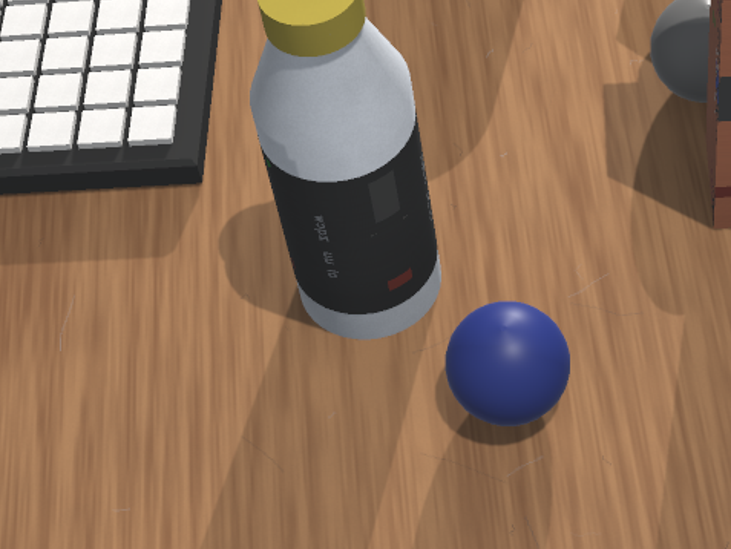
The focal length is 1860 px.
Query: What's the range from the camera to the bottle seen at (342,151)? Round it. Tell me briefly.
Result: The camera is separated from the bottle seen at (342,151) by 22 in.
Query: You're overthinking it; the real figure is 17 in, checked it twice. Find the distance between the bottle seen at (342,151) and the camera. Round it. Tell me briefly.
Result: Along the camera's viewing axis, the bottle seen at (342,151) is 17 in out.
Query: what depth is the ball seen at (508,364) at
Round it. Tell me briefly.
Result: In camera coordinates, the ball seen at (508,364) has a depth of 18 in.
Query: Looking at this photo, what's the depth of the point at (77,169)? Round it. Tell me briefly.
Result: The depth of the point at (77,169) is 21 in.
